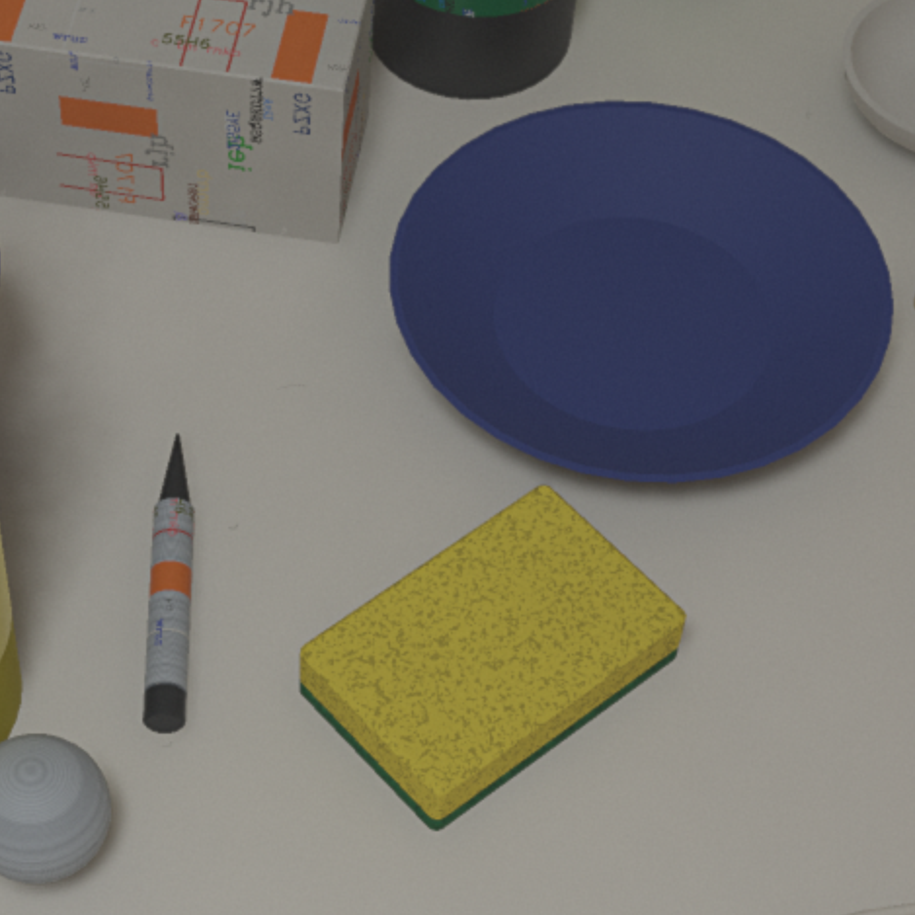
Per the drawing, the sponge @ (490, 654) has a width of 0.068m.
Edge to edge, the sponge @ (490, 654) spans 0.068m.
